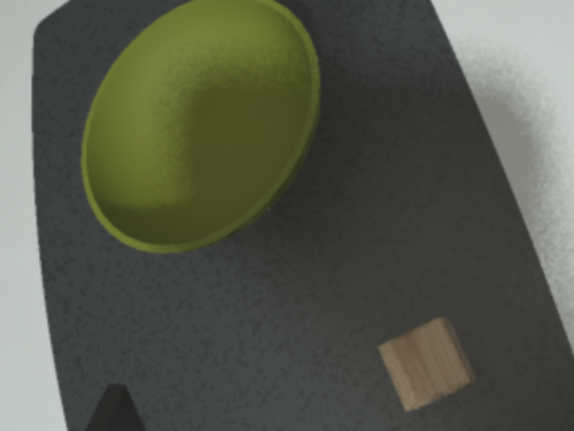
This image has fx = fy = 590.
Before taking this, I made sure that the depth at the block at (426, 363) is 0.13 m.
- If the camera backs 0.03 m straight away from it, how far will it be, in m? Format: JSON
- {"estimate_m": 0.16}
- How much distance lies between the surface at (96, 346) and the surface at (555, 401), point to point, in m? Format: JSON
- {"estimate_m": 0.147}
